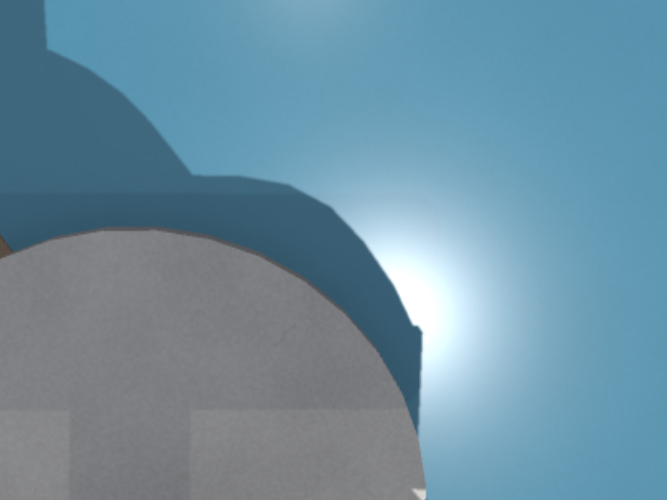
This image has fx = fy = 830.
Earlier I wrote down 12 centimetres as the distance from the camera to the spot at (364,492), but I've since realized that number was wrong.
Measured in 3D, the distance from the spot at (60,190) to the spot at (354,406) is 5.9 centimetres.
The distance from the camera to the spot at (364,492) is 14 centimetres.
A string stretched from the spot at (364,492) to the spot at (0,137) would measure 8.3 centimetres.
